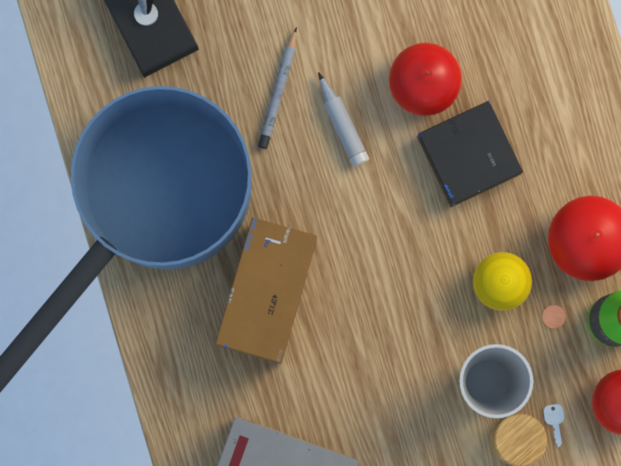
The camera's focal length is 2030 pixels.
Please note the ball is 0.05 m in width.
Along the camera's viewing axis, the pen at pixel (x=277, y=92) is 1.79 m out.
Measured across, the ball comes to 0.05 m.
